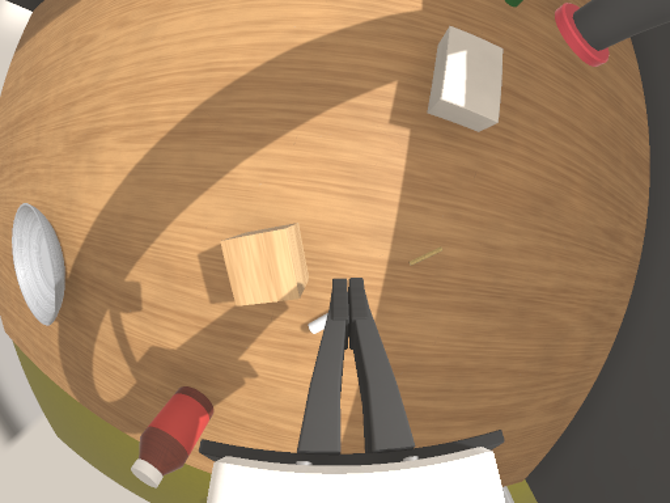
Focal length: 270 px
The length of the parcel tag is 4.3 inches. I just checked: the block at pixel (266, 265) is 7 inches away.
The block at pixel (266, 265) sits 7 inches from the camera.
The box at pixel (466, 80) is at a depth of 6 inches.
